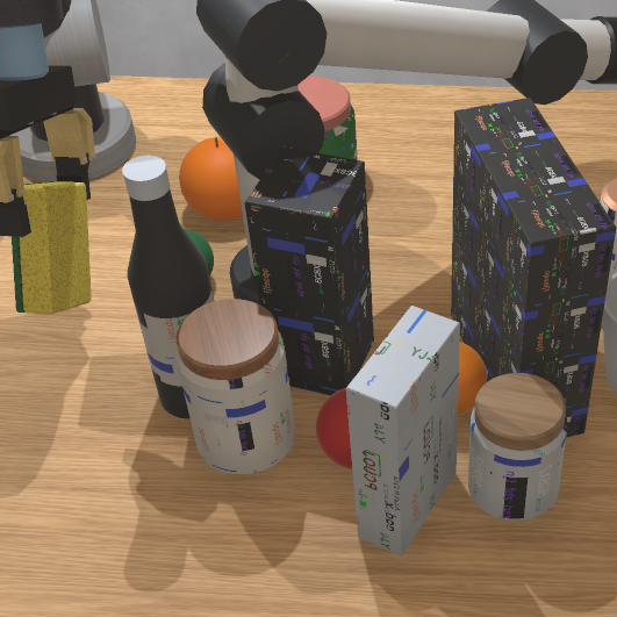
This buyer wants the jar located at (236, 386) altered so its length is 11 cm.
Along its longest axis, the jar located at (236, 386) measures 14 cm.
